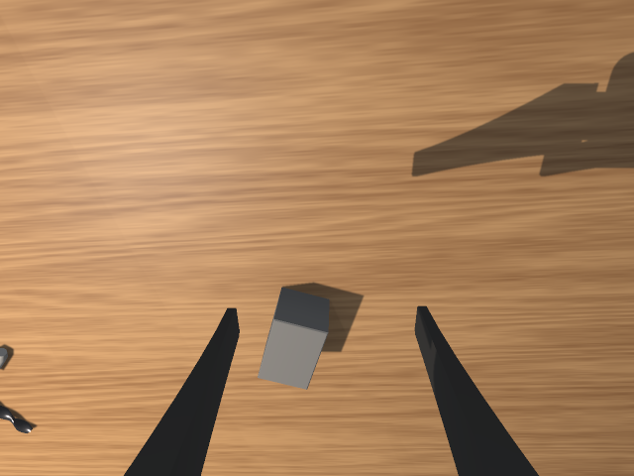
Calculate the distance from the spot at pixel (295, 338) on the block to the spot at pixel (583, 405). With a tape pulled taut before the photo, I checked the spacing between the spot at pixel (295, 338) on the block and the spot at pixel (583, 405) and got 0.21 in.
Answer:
That 0.21 in doesn't fit this picture. I'd estimate 12 in.
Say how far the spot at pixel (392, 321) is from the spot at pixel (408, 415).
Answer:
4.8 in
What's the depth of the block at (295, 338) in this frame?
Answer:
11.3 in
